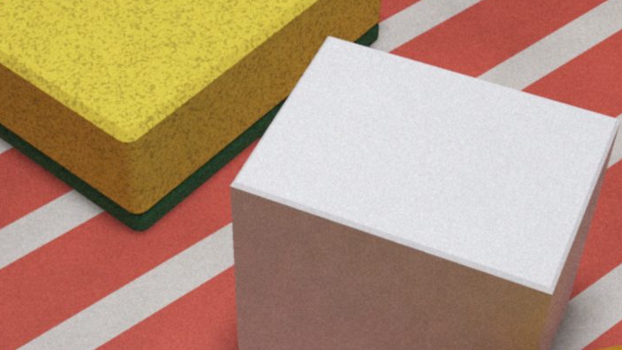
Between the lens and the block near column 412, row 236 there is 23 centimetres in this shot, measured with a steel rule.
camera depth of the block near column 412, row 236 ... 23 centimetres.
